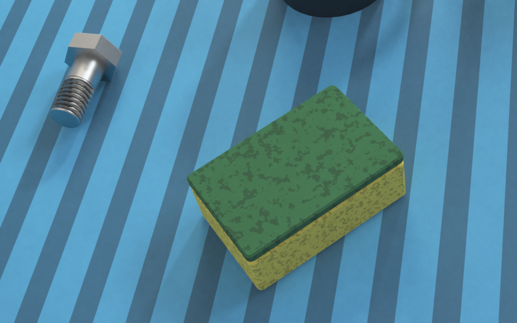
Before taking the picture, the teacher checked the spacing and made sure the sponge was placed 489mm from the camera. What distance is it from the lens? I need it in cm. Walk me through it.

Depth = 48.9 cm, as given
Answer: 48.9 cm
